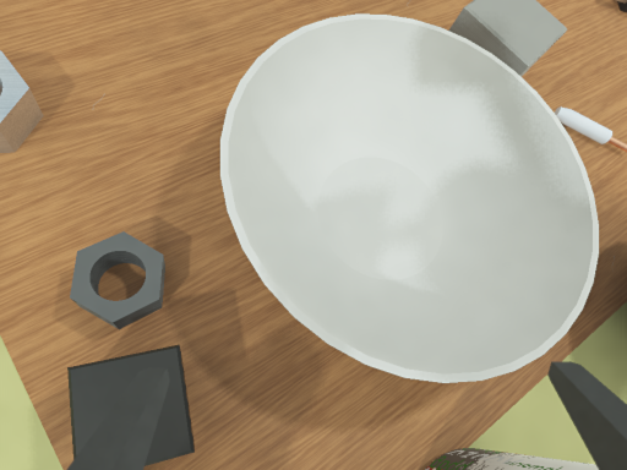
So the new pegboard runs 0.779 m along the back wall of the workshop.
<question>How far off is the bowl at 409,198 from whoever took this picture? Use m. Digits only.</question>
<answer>0.237</answer>
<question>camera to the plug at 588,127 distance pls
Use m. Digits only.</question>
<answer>0.286</answer>
